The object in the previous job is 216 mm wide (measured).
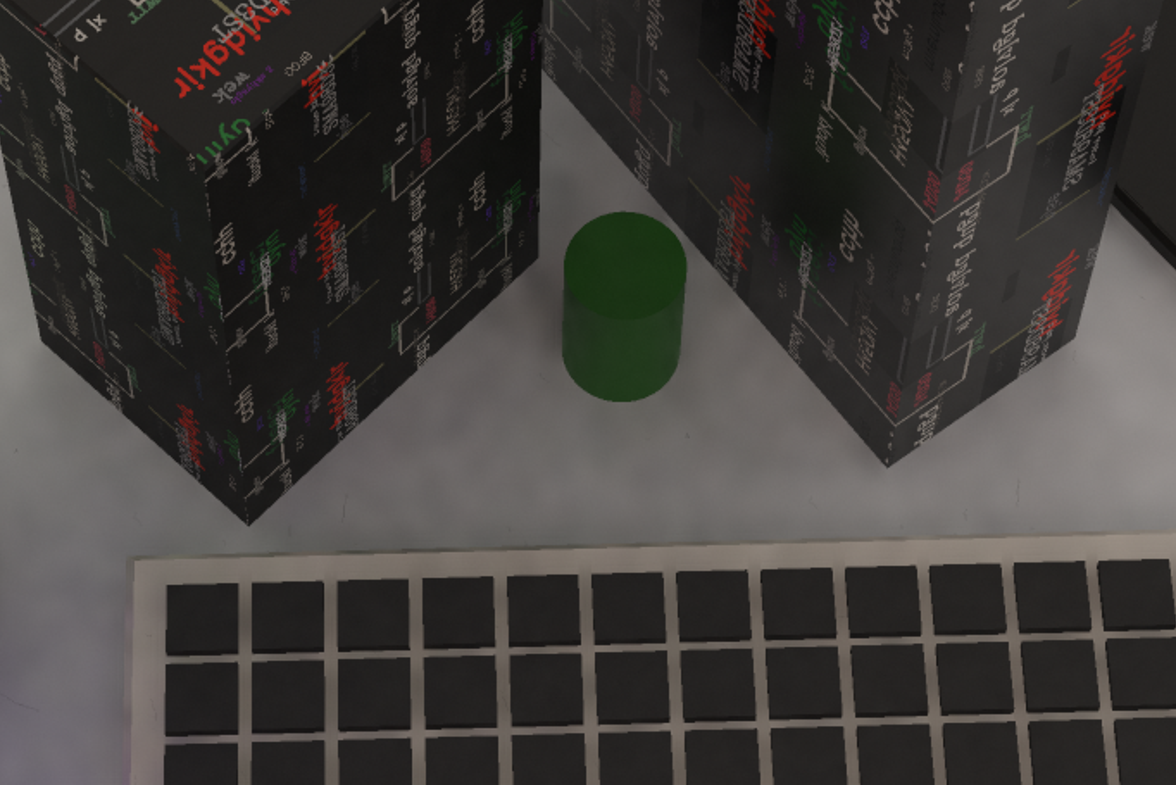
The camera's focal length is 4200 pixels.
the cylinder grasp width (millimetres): 27
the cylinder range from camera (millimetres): 945
